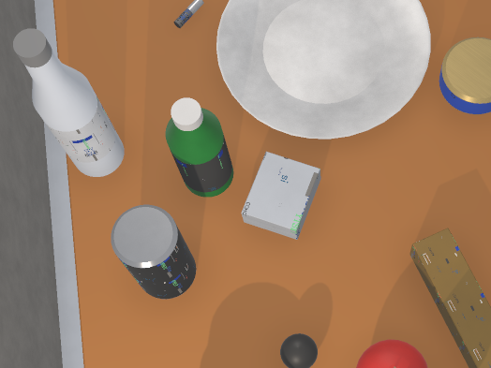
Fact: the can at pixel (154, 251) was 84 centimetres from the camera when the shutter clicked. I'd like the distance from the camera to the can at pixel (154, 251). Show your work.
Distance = 84.0 cm (given)
Answer: 84.0 cm
